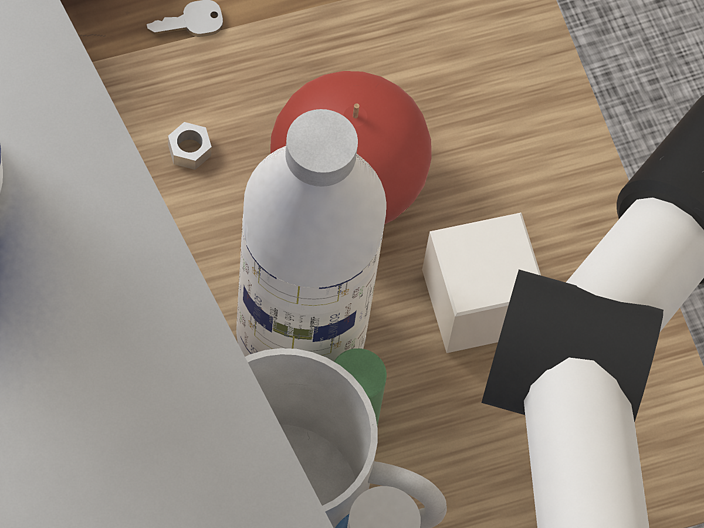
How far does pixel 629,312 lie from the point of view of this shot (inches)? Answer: It's 40.6 inches away.
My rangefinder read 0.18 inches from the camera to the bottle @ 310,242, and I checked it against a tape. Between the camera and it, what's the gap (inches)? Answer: 0.18 inches can't be right. It looks like about 47.4 inches.
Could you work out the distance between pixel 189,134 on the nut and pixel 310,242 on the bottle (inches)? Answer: That's roughly 7.9 inches.
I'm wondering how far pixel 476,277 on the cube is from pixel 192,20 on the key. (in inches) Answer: roughly 8.5 inches
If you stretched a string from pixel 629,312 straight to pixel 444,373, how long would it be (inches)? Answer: Looks like 12.6 inches.
